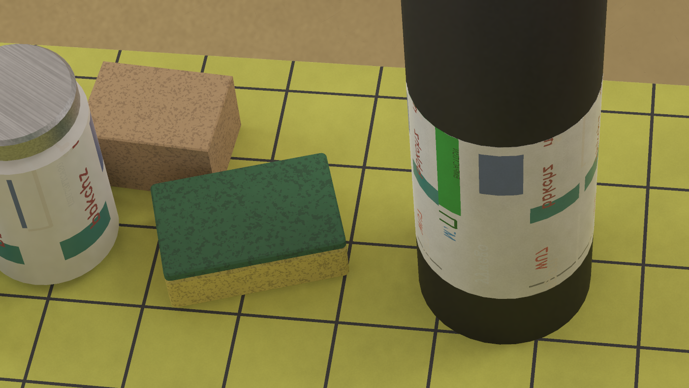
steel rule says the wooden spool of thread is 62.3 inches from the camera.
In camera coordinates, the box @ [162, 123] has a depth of 39 inches.
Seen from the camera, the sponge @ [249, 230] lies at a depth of 37.7 inches.
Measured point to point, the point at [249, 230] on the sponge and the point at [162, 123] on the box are 3.1 inches apart.
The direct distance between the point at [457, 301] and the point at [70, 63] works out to 11.5 inches.
